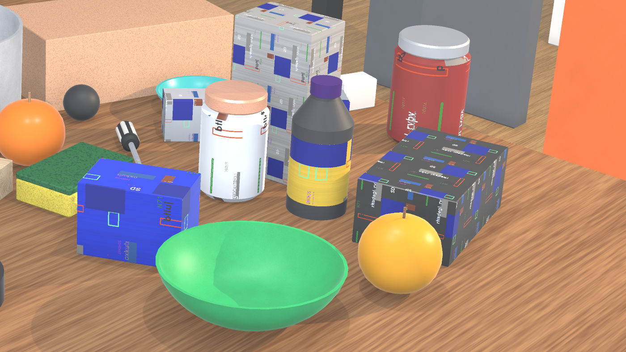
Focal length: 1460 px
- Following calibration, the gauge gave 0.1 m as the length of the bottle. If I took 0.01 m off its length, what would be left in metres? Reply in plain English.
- That comes to 0.09 m.
